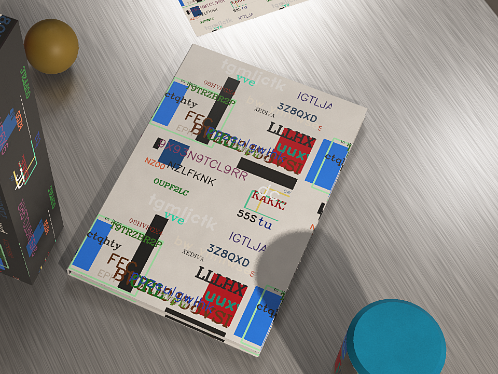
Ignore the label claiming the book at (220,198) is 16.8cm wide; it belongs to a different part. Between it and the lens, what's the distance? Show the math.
Physical size ≈ 16.7 cm
Edge pixels: (131, 153), (312, 233)
Size in the image = sqrt((312 - 131)^2 + (233 - 153)^2) = 198 px
Focal length ≈ 1040 px
Depth = focal length * physical size / size in the image = 1040 * 16.7 / 198 = 87.7 cm
